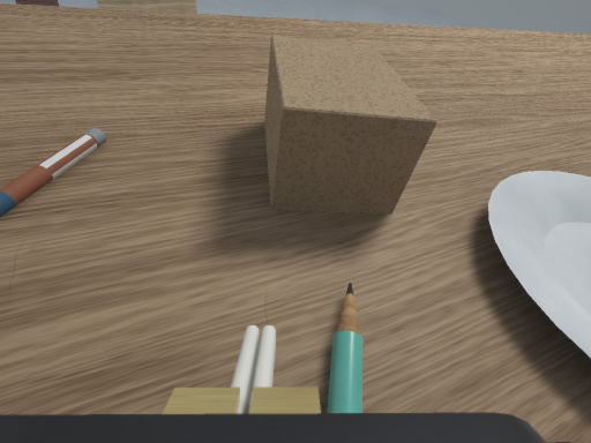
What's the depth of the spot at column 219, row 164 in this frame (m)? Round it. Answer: 0.2 meters from the camera.
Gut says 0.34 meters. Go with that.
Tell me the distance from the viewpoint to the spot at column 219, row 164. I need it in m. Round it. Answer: 0.2 meters.
